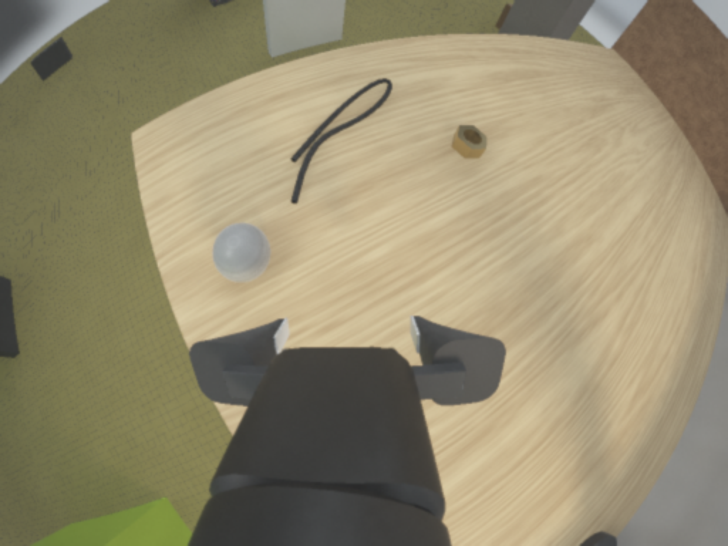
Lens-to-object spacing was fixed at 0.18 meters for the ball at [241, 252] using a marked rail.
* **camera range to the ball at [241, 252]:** 0.18 meters
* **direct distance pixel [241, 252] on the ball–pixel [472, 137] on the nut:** 0.251 meters
